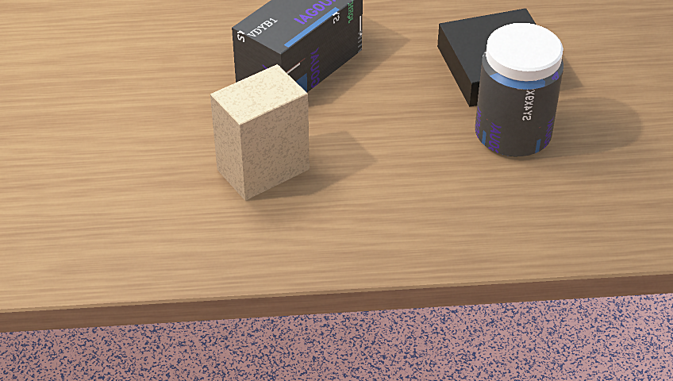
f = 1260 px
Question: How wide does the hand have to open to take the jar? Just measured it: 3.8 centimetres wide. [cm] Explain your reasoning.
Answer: True size = 3.8 cm (as stated)
Answer: 3.8 cm
